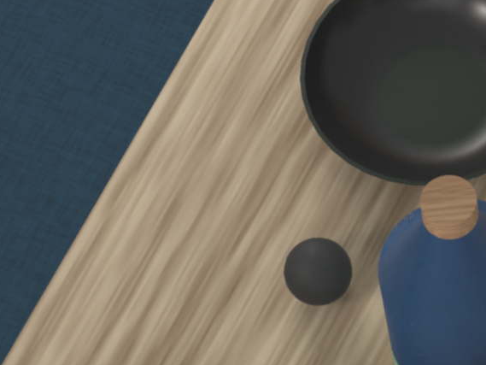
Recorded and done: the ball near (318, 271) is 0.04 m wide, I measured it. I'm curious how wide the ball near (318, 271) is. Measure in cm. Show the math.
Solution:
Actual size = 4.0 cm (as stated)
No estimate is needed, so the answer is 4.0 cm.
